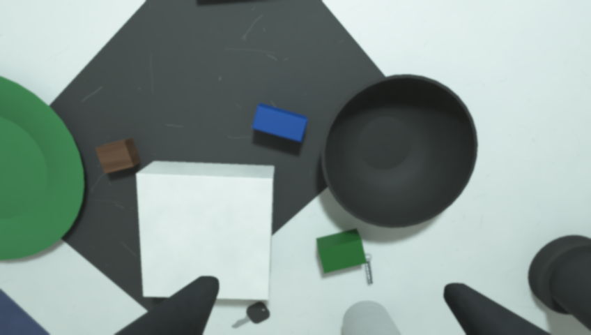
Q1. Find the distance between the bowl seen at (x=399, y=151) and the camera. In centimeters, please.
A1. 39.4

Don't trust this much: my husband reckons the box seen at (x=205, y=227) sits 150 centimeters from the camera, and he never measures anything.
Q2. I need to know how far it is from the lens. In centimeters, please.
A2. 36

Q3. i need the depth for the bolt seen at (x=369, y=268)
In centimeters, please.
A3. 42.4

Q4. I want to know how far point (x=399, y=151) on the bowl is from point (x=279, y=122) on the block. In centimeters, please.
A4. 13.1

